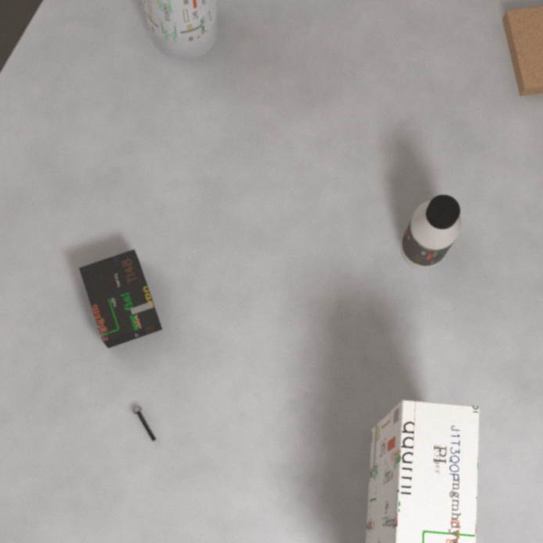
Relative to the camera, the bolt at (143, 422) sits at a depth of 38 in.
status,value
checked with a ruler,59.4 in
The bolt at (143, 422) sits 59.4 in from the camera.
